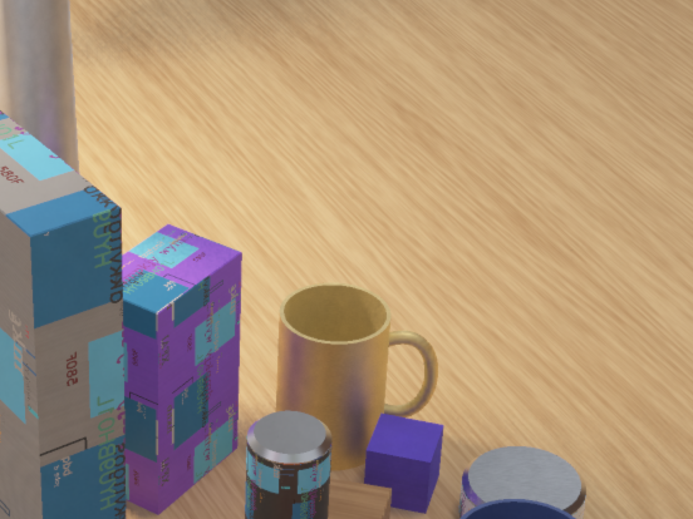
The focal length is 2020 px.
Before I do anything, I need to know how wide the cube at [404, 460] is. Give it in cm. about 5.1 cm
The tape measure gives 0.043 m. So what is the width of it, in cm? 4.3 cm
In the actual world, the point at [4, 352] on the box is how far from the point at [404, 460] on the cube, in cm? about 27.9 cm
